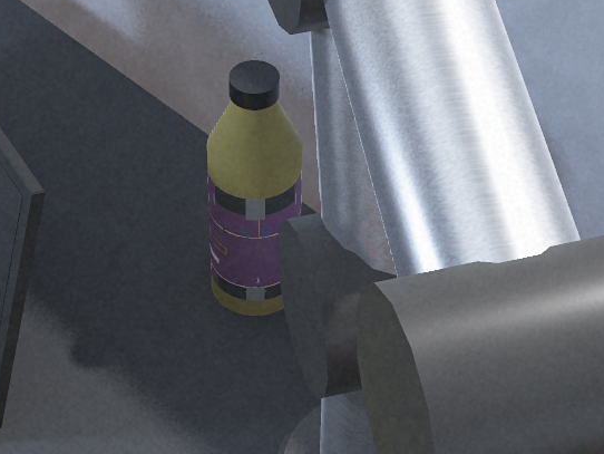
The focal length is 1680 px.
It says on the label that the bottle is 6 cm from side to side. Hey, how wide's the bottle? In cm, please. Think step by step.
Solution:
Actual span = 6.0 cm (as stated)
Answer: 6.0 cm
